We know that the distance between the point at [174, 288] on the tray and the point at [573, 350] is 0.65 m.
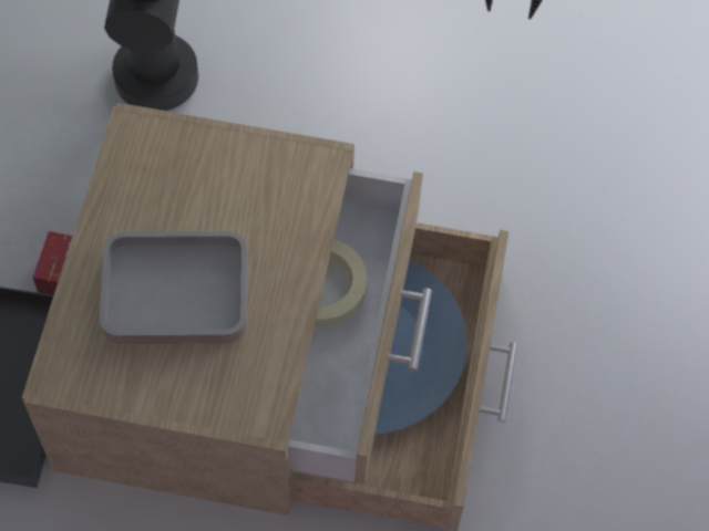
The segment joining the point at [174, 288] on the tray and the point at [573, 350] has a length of 0.65 m.
